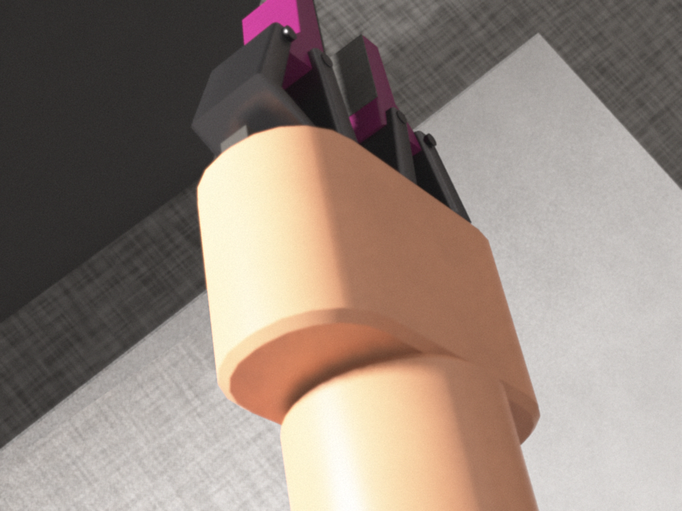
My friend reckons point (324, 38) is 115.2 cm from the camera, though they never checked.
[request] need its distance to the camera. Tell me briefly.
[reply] Roughly 155.3 cm from the viewpoint.
